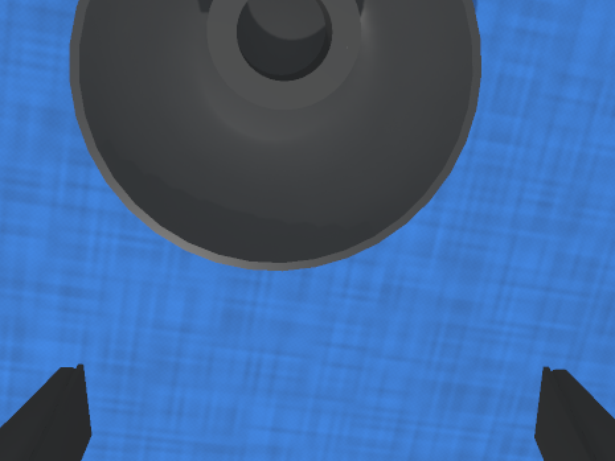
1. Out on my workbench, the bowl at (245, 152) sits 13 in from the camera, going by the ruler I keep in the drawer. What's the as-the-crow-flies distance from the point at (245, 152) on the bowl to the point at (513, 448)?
8 in
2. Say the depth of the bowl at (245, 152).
13 in
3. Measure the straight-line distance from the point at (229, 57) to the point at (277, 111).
1.6 in
